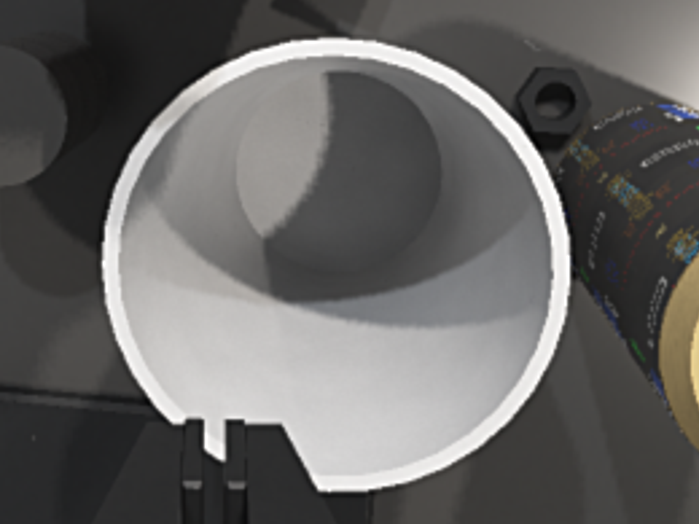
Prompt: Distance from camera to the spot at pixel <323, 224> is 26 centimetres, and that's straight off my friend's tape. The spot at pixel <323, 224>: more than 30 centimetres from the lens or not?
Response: No.

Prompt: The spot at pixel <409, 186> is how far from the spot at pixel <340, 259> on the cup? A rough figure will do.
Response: 2 centimetres.

